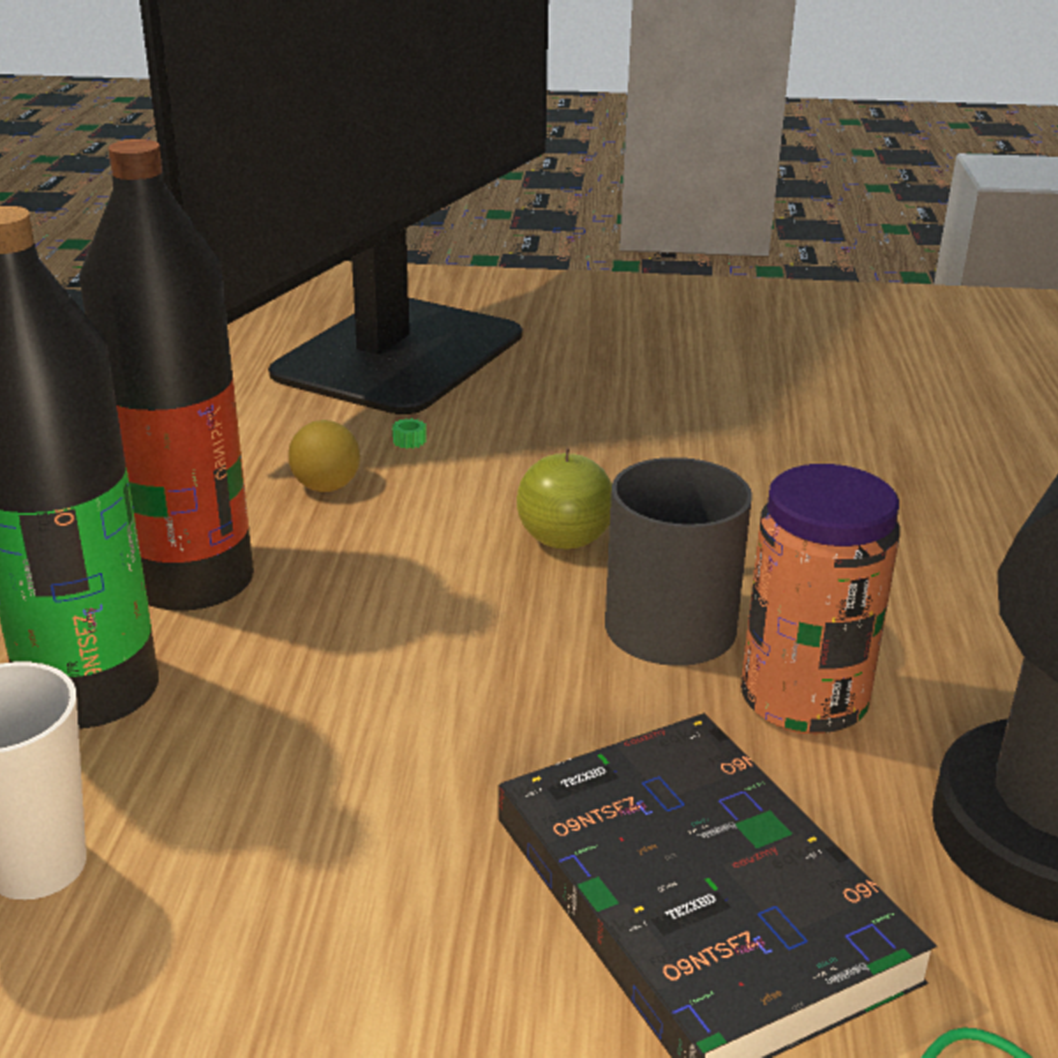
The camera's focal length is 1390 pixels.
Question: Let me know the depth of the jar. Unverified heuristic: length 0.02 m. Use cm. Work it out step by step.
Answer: True size: about 16.5 cm
Opposite edges: (804, 733), (838, 463)
Size in pixels = sqrt((838 - 804)^2 + (733 - 463)^2) = 272 px
Depth = focal length * true size / size in pixels = 1390 * 16.5 / 272 = 84.3 cm
